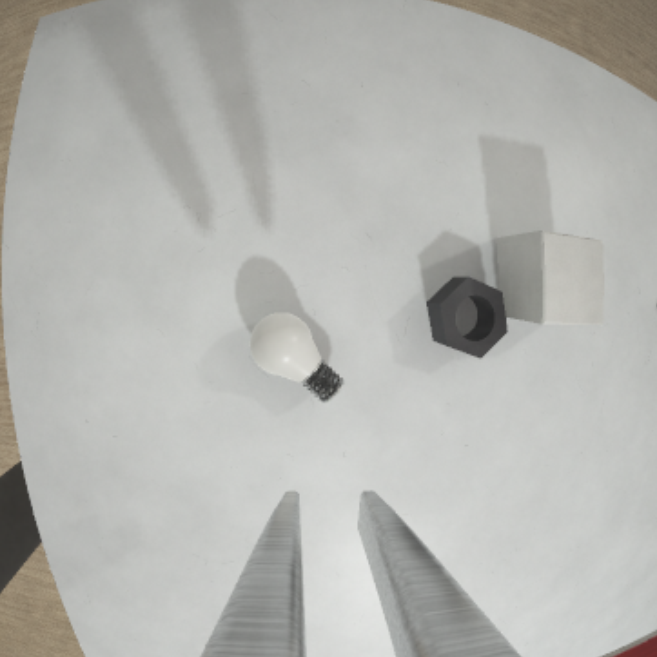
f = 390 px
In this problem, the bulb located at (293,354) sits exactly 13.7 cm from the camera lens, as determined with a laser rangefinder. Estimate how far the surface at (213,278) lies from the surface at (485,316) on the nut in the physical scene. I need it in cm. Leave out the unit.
11.4

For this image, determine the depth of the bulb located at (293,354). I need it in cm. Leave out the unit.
13.7

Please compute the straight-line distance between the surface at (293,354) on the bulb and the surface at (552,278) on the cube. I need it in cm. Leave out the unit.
10.2

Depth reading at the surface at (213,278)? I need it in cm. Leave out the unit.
15.3

